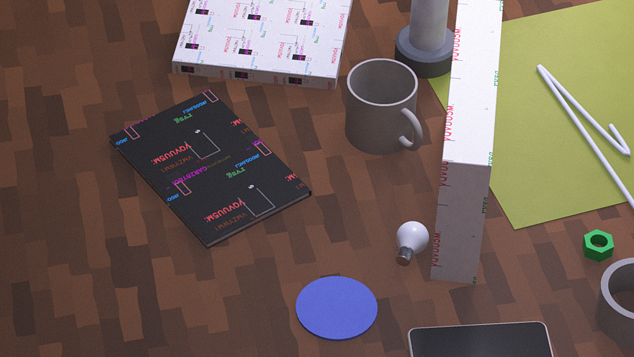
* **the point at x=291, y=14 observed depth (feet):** 7.1
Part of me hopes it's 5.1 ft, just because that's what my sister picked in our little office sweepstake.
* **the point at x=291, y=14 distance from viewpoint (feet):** 7.1
